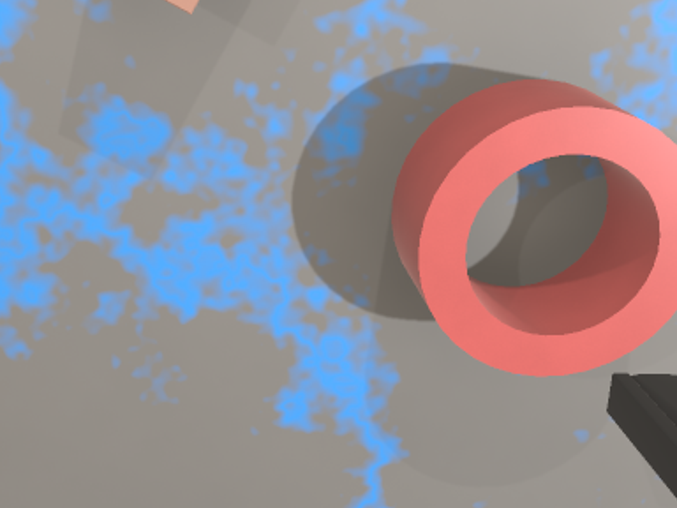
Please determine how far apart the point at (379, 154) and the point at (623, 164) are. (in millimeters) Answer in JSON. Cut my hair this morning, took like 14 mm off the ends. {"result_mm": 96}
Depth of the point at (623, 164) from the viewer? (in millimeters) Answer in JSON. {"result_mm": 399}
